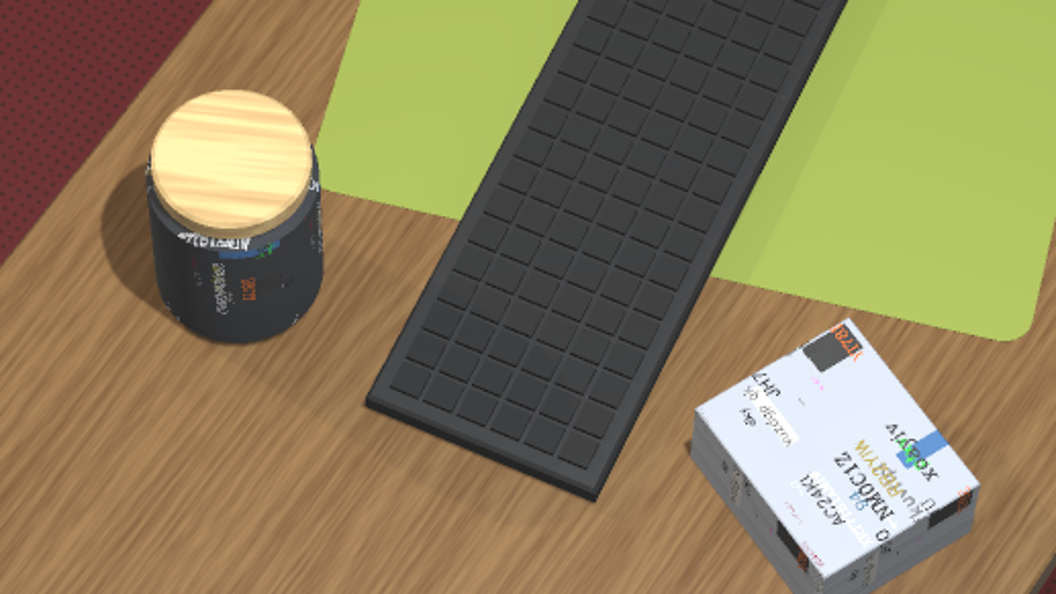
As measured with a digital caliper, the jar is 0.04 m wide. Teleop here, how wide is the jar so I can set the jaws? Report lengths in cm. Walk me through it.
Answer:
Actual span = 4.0 cm (as stated)
Answer: 4.0 cm
